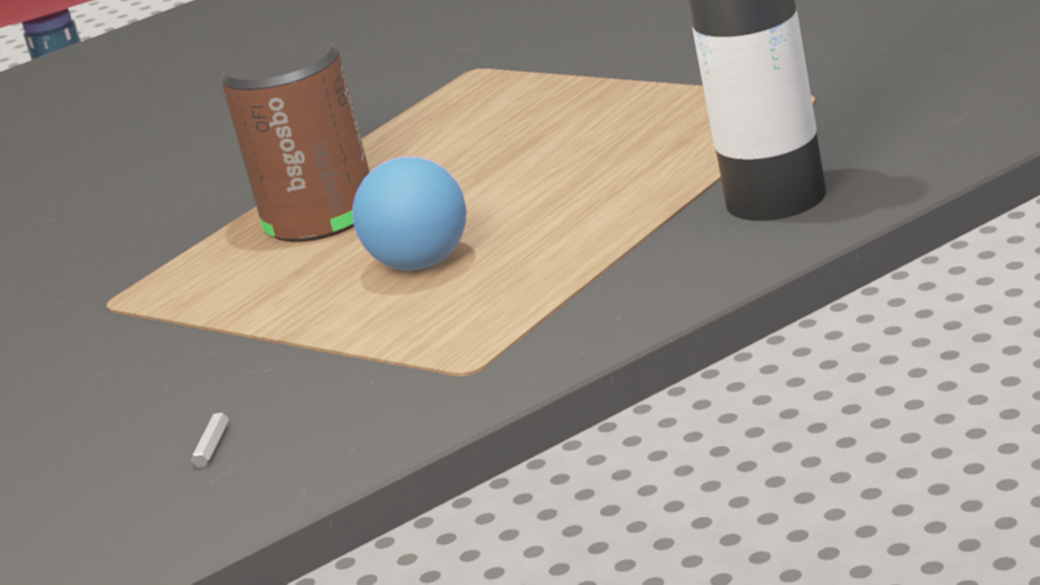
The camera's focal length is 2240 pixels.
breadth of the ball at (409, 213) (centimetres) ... 6.5
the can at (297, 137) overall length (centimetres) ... 12.5
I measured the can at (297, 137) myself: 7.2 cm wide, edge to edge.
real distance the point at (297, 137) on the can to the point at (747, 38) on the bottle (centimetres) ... 29.1
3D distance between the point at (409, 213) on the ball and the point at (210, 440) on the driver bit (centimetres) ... 18.9
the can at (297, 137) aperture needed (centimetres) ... 7.2
